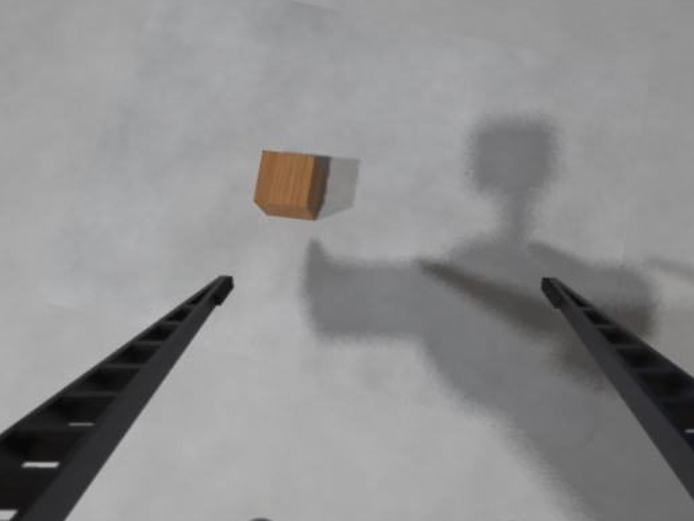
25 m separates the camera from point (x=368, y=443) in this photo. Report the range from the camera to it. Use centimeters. Roughly 25.2 cm. The 25 m figure must have the wrong number or unit.
